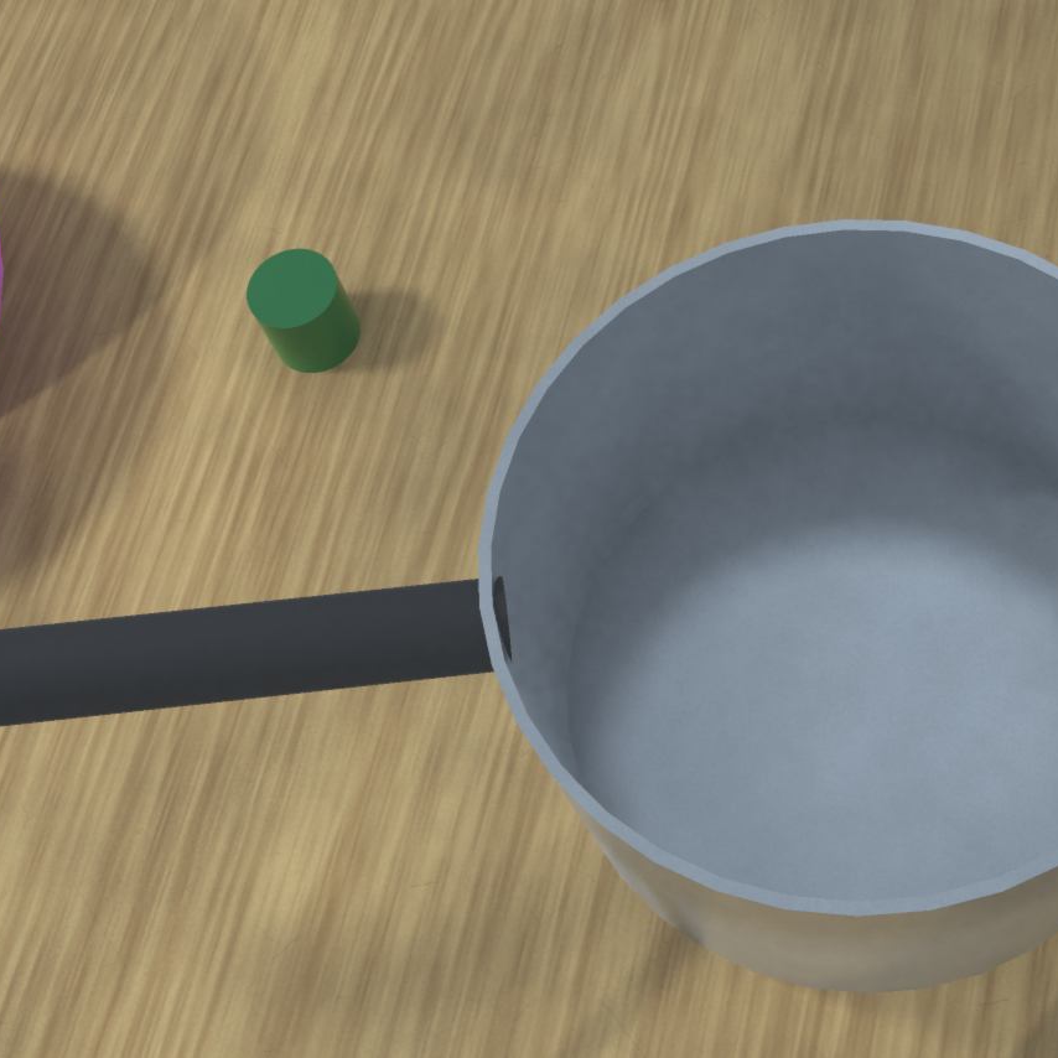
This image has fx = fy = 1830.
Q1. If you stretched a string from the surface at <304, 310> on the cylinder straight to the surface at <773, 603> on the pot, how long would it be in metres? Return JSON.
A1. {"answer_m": 0.164}

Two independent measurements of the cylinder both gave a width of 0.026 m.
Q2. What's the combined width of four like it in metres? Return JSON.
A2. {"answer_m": 0.104}

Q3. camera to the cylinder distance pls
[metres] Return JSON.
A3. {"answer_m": 0.519}

